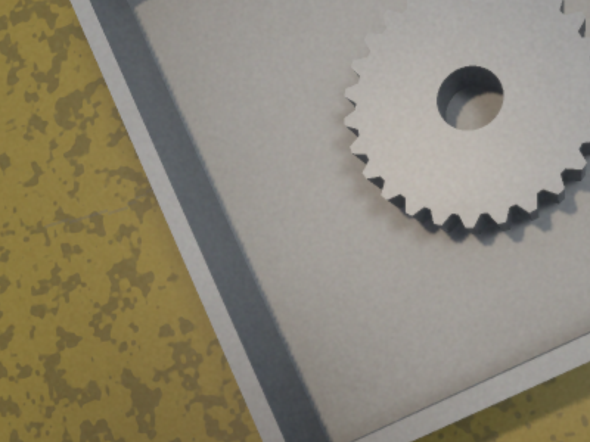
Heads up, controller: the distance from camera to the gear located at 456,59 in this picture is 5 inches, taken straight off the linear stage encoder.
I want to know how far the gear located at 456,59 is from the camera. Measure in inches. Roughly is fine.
5 inches.

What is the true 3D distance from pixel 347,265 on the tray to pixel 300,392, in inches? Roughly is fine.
~1 inch.

